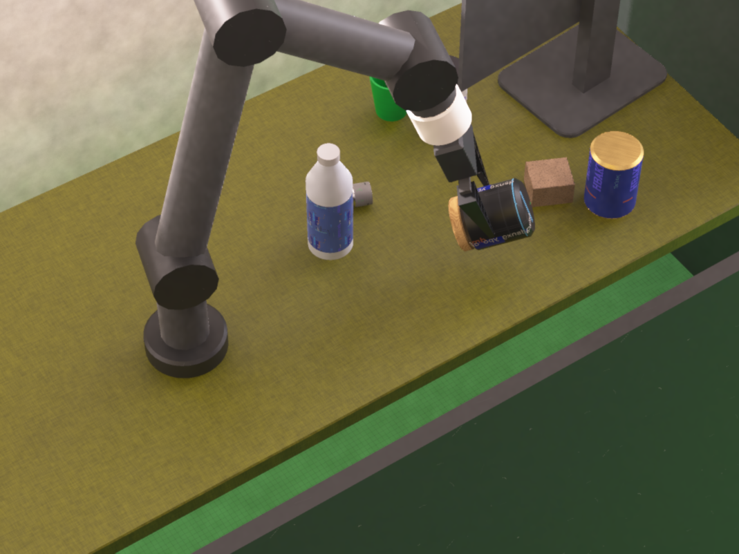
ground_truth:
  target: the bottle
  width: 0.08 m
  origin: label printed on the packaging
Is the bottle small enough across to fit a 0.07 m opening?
no
